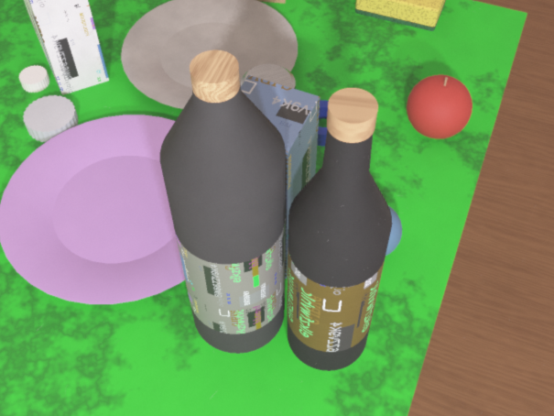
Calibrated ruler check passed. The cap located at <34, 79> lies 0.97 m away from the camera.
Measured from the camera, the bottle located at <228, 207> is 0.53 m away.
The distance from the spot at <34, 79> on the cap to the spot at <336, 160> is 0.62 m.
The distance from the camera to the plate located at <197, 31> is 1.05 m.
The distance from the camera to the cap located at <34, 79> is 0.97 m.
